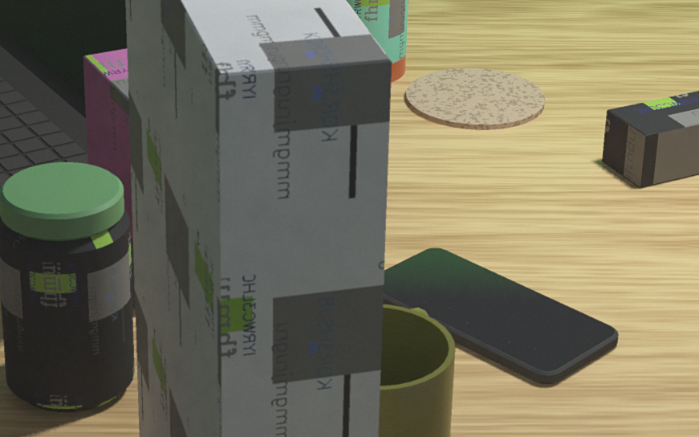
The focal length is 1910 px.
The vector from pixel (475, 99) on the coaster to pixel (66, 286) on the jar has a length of 47.3 centimeters.
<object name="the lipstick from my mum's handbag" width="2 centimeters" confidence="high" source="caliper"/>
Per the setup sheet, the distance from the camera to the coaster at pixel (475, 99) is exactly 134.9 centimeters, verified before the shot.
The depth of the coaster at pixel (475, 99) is 134.9 centimeters.
